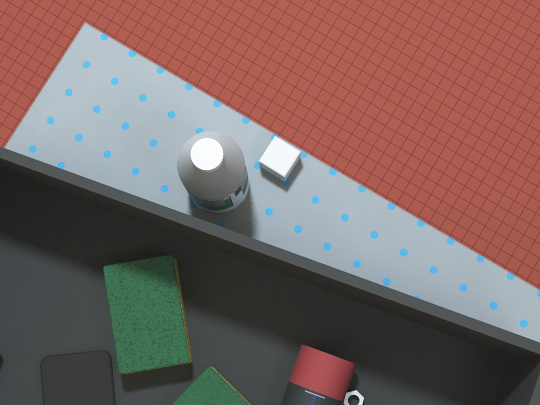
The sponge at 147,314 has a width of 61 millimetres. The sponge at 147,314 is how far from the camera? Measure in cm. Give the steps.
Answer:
Real span ≈ 6.1 cm, as given
Endpoints: (111, 320), (184, 308)
Apparent span = √((184 − 111)² + (320 − 308)²) = 74 px
Focal length ≈ 1130 px
Distance from the camera = focal length × real span / apparent span = 1130 × 6.1 / 74 = 93.1 cm
